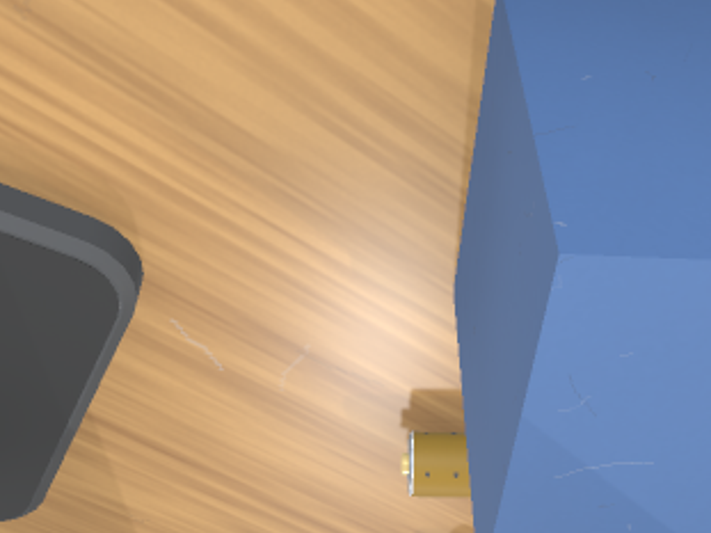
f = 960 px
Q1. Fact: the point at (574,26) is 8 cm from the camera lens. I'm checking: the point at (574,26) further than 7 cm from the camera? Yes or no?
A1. yes

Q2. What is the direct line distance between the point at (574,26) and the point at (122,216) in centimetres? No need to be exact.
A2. about 5 cm

